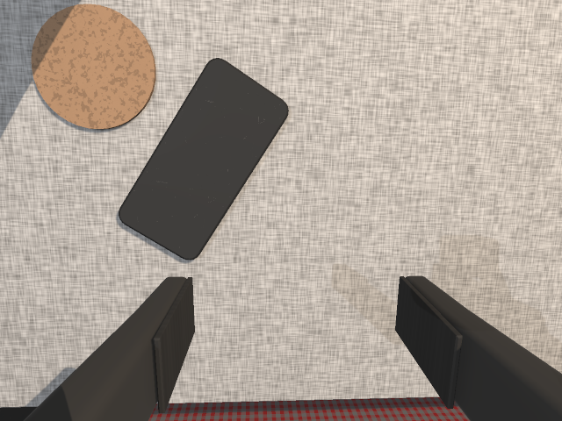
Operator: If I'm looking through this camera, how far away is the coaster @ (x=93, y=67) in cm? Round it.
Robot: approx. 27 cm
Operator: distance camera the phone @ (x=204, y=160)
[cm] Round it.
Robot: approx. 28 cm
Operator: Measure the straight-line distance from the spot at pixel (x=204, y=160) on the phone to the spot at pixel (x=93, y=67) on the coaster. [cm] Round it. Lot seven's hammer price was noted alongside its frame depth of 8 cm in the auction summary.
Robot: approx. 11 cm
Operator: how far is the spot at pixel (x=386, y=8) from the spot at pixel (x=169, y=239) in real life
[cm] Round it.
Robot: approx. 26 cm
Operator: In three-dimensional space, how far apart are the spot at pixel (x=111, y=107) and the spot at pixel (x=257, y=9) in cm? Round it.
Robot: approx. 14 cm
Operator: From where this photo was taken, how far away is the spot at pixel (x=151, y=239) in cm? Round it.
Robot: approx. 29 cm
